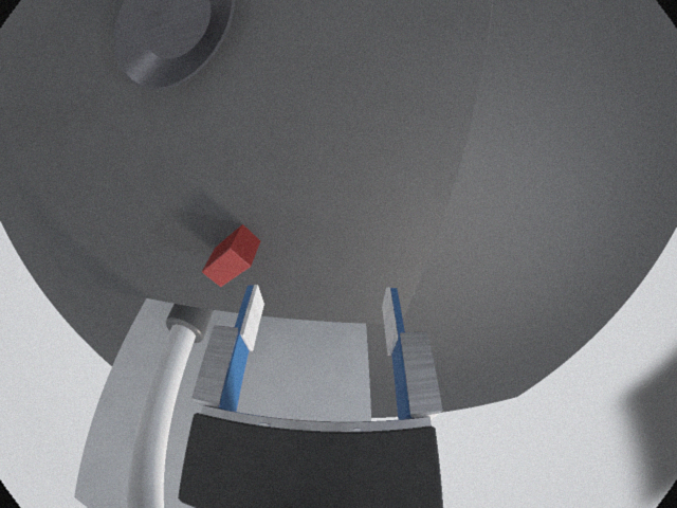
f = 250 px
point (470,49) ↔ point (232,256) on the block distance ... 32.4 centimetres.
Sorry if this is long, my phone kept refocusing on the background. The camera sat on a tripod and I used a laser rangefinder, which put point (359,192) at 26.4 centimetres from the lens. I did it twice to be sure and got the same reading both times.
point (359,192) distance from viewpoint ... 26.4 centimetres.
